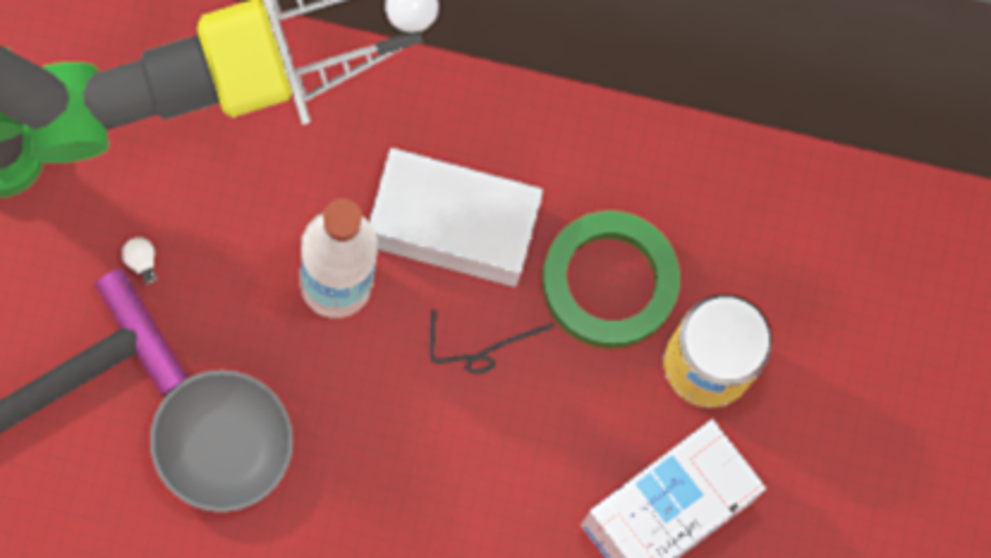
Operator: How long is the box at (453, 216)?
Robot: 0.13 m
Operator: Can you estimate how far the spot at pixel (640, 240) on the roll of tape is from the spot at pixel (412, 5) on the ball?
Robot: 0.34 m
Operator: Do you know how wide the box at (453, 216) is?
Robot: 0.08 m
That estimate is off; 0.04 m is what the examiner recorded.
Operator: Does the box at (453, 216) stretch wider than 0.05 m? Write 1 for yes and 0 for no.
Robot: 0
